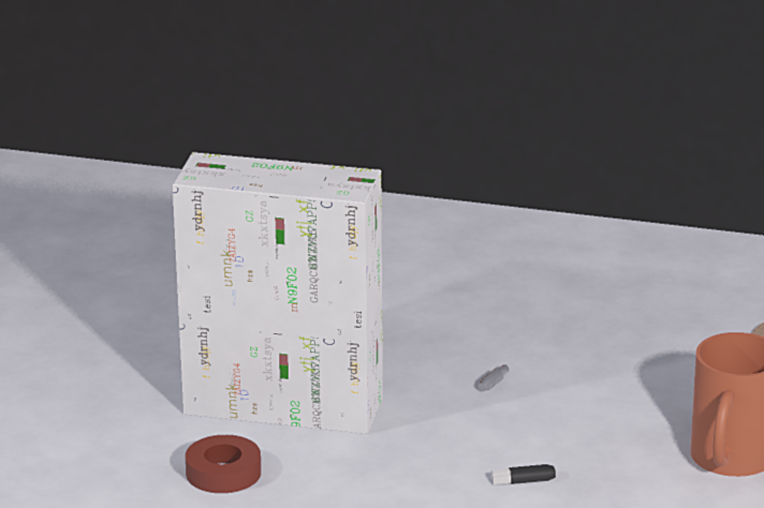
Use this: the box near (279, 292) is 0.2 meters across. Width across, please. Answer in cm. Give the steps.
Actual span ≈ 20.0 cm, as given
So the width is 20.0 cm.
